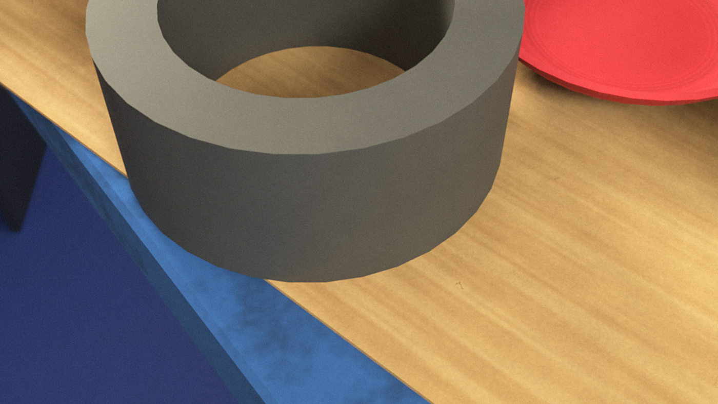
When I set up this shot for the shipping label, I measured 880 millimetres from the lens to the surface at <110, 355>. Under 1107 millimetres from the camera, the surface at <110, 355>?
yes
